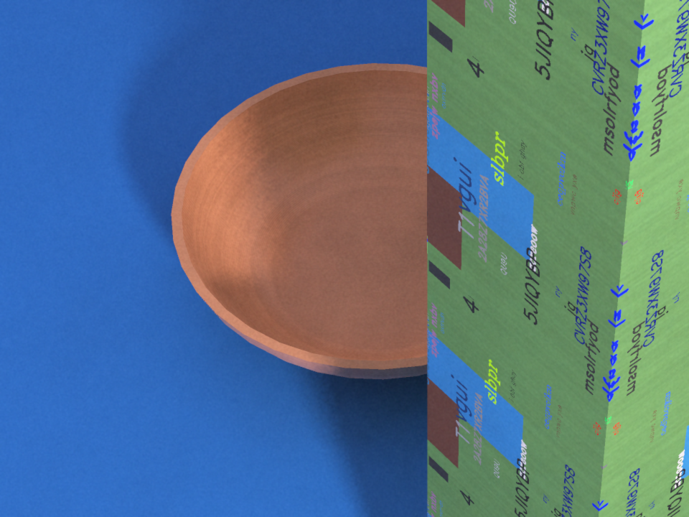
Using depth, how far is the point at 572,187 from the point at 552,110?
I'd say 16 mm.
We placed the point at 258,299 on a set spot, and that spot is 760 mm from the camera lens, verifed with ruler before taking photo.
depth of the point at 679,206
The camera is 474 mm from the point at 679,206.
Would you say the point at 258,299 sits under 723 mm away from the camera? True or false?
false
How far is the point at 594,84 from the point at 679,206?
Straight line: 39 mm.
